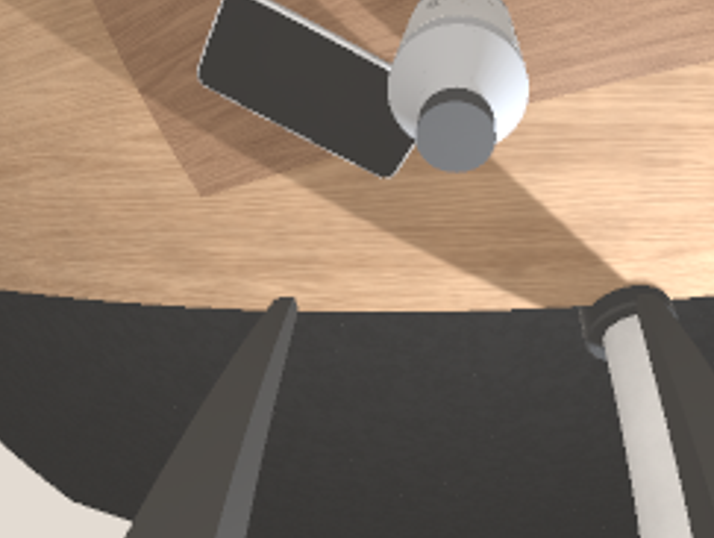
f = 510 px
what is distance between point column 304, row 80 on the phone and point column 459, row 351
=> My estimate is 1407 millimetres.
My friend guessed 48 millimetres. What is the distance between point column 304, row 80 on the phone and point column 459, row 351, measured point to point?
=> Looks like 1407 millimetres.
